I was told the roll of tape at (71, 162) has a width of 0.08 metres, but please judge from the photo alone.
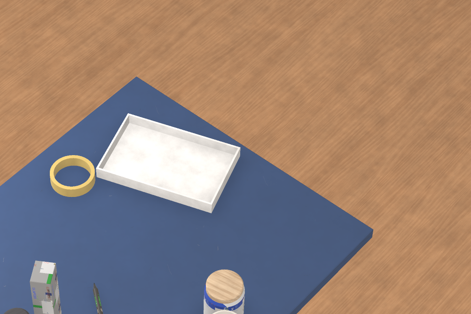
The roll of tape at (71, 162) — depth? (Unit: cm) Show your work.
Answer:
True size ≈ 9.5 cm
Endpoints: (50, 176), (94, 176)
Size in pixels = 94 - 50 = 44 px
Focal length ≈ 1430 px
Distance from the camera = focal length · true size / size in pixels = 1430 · 9.5 / 44 = 308.8 cm
